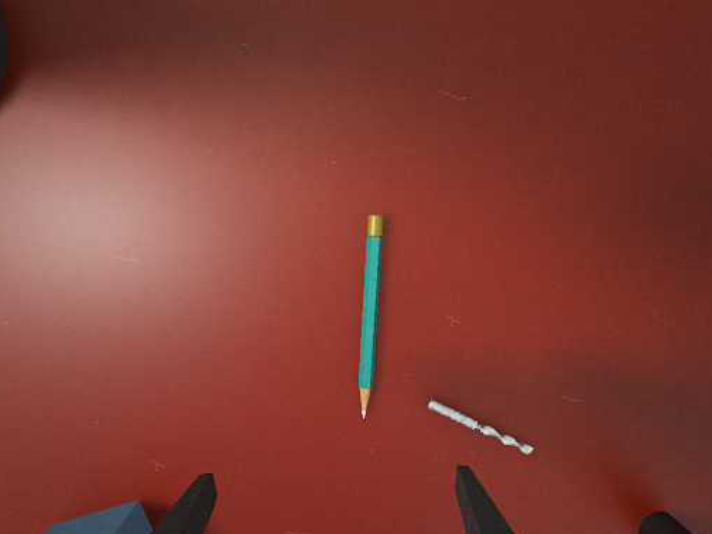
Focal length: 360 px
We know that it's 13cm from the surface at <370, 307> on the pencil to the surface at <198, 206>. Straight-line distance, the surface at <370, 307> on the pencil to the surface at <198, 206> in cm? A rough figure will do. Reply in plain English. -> 13cm, going by the figure you gave.
